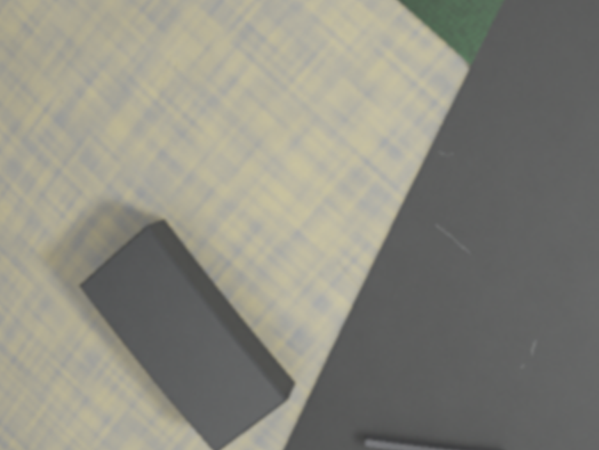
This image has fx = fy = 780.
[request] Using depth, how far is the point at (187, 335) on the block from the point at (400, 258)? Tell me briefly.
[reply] Close to 10.8 centimeters.
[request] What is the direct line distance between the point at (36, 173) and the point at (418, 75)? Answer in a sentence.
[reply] That's roughly 20.4 centimeters.
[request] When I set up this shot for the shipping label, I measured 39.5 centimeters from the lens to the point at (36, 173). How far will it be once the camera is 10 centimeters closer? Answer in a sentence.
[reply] Going by the figure you gave, it's 29.5 centimeters.
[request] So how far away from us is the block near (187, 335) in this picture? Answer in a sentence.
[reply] It's 36.2 centimeters away.
